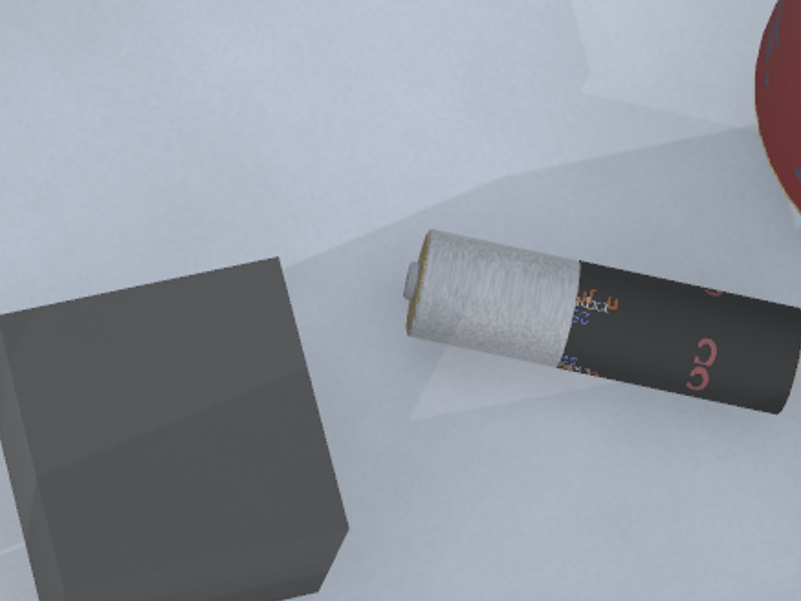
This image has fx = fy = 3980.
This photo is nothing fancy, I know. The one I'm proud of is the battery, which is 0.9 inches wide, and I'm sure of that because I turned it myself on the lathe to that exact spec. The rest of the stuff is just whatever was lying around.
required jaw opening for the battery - 0.9 inches
